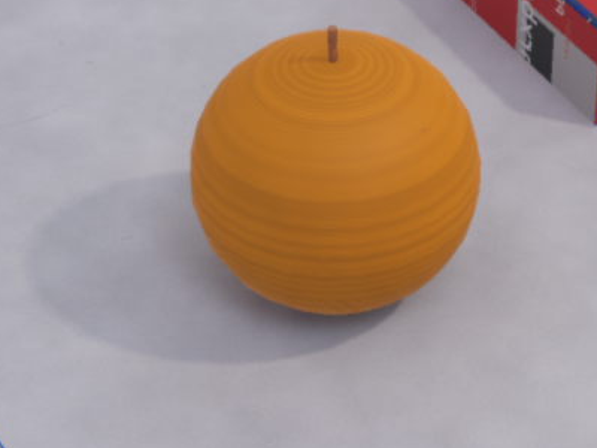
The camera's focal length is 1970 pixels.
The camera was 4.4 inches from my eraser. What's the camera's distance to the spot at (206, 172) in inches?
20.4 inches
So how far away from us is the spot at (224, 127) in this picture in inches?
20.3 inches
